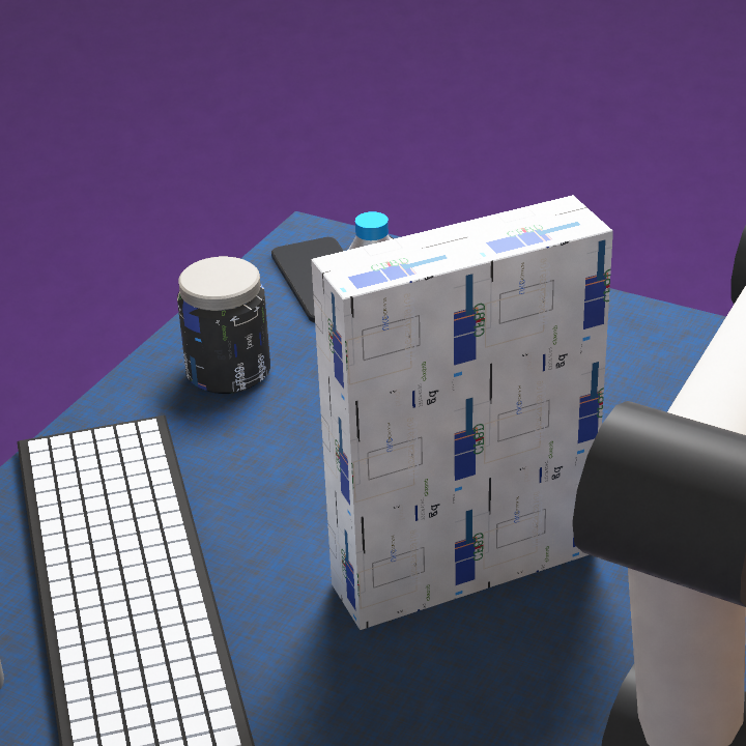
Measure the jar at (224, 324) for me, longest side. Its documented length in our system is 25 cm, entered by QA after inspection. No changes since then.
The longest visible dimension of the jar at (224, 324) is 25 cm.

